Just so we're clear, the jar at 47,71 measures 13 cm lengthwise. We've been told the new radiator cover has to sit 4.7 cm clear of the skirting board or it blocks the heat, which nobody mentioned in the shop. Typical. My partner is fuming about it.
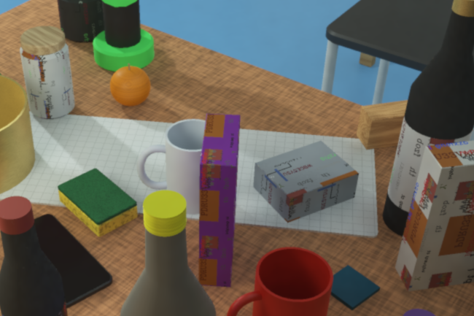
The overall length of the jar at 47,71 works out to 13 cm.
